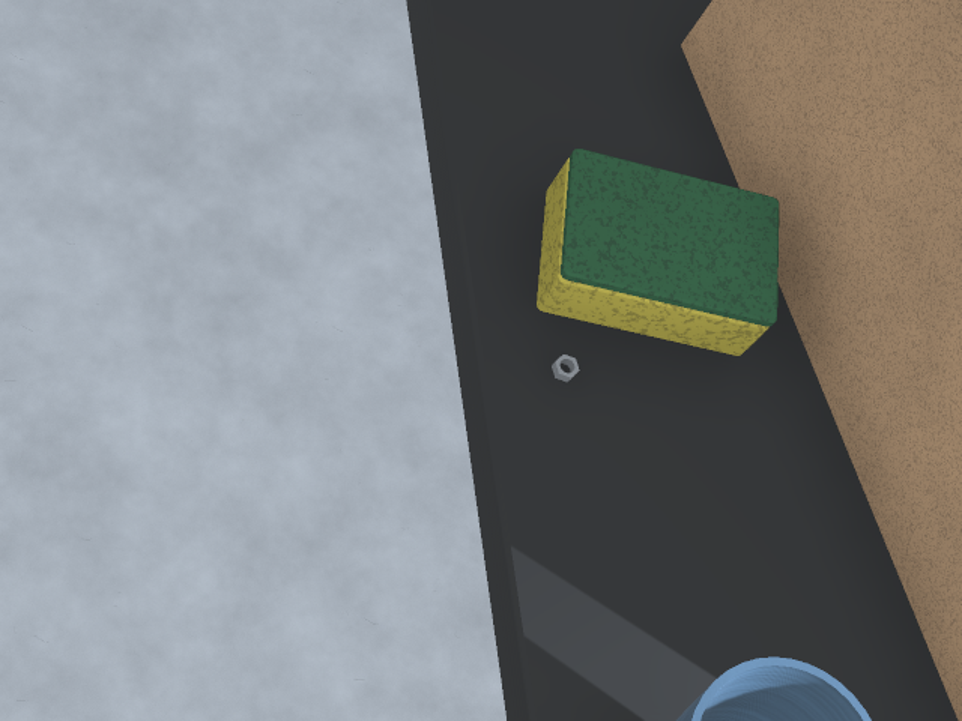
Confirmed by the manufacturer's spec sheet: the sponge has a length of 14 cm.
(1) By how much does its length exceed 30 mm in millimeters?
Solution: 110 mm
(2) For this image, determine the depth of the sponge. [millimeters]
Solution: 1040 mm
